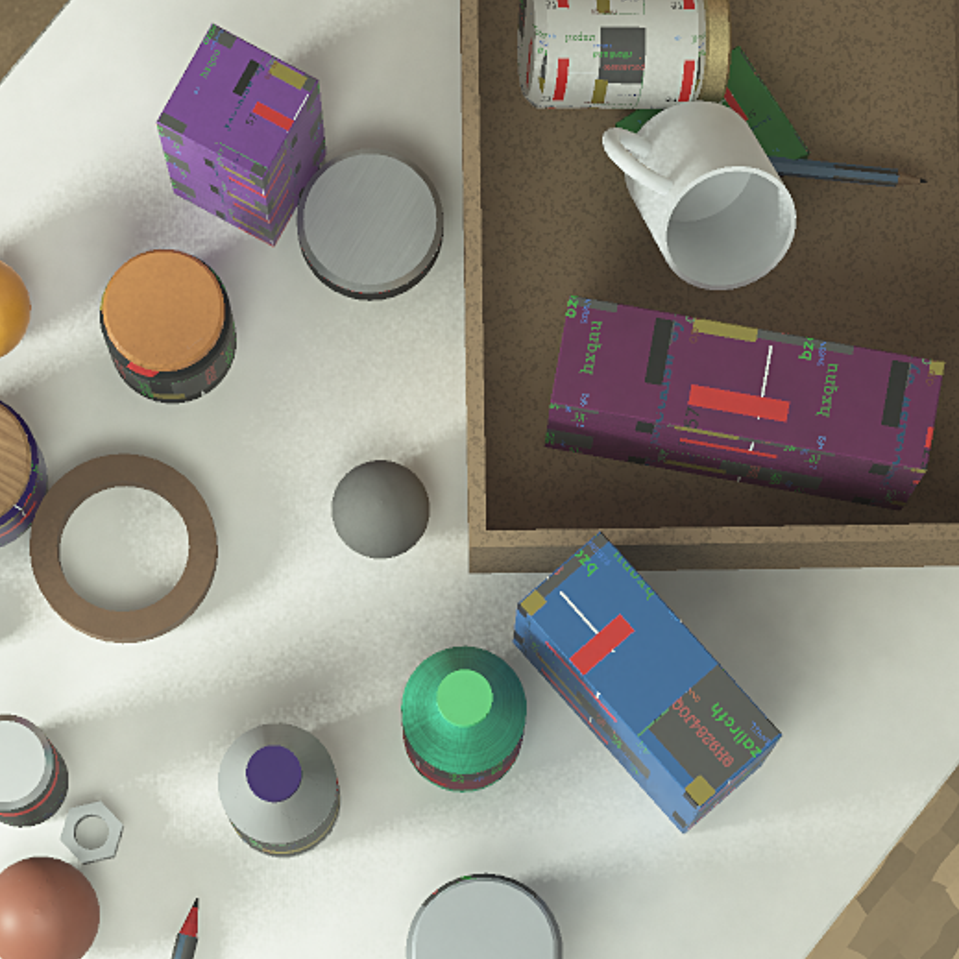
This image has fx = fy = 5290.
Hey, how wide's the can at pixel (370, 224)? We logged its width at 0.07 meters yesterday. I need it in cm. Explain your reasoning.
Physical size ≈ 7.0 cm (given)
There's nothing to calculate: the width is 7.0 cm.
